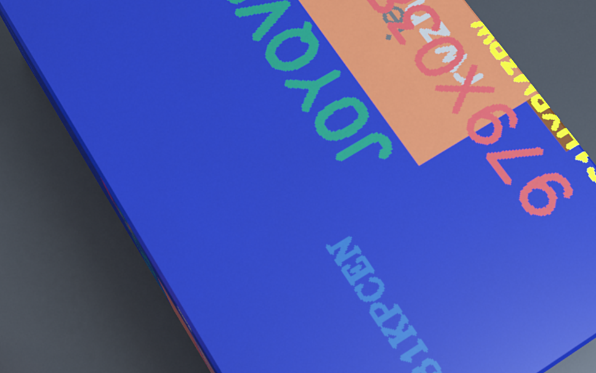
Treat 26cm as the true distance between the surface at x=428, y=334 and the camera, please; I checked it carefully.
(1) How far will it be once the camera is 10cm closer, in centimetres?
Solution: Going by the figure you gave, it's 16cm.
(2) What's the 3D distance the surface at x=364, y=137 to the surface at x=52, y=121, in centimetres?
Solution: I get 15.2cm.
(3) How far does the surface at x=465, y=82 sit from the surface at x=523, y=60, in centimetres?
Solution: 11cm
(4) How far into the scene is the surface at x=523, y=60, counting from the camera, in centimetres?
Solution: 38.6cm from the camera.
